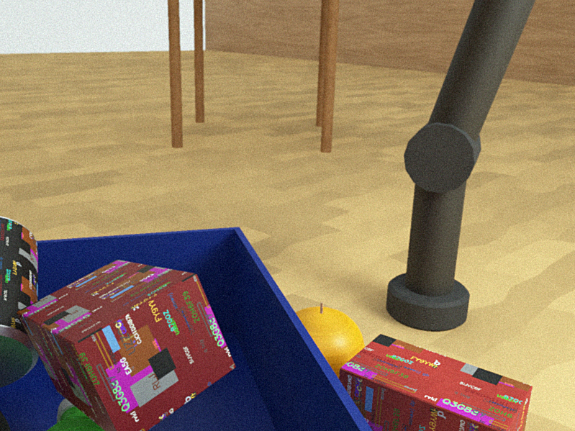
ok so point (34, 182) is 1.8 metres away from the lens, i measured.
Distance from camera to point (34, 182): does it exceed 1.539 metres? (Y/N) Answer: Y.
